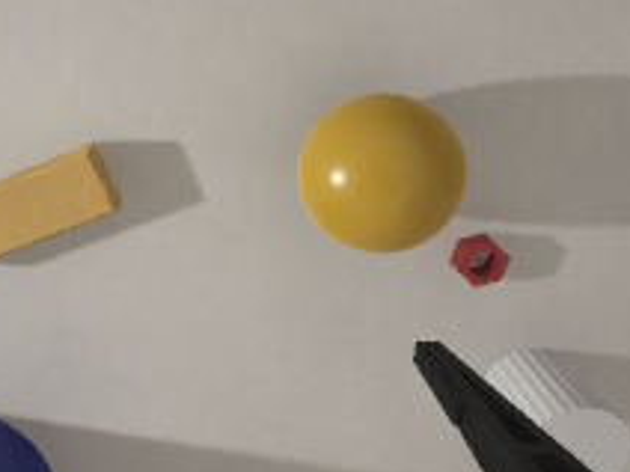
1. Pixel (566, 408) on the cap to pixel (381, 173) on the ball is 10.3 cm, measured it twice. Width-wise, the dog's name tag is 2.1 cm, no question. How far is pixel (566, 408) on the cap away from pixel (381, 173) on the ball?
10.3 cm.
